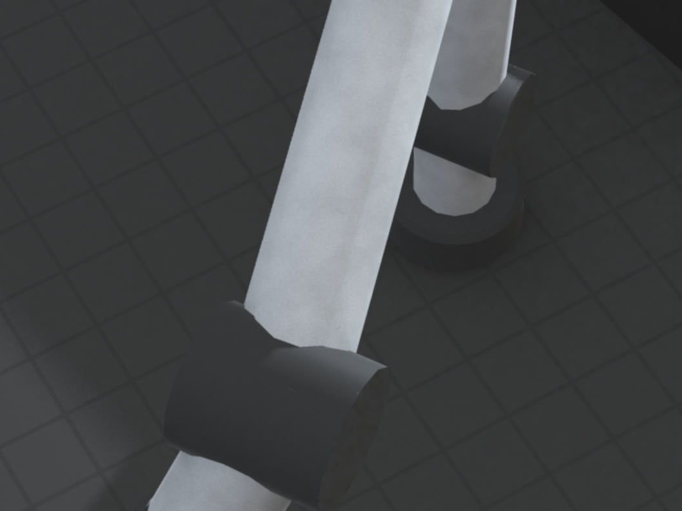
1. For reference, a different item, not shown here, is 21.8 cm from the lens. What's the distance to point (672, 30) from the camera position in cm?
155.1
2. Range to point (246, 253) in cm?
150.3
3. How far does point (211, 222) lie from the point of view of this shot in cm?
151.4
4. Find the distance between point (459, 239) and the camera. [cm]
146.7
